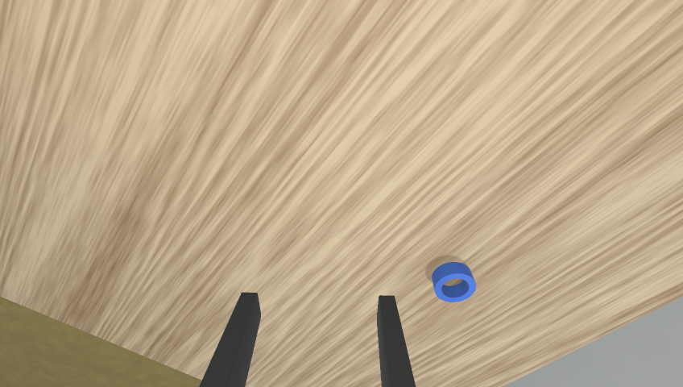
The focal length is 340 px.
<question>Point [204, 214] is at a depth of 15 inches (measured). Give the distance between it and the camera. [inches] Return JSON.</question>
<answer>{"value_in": 15}</answer>
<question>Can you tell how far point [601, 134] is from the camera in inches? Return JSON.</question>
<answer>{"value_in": 12}</answer>
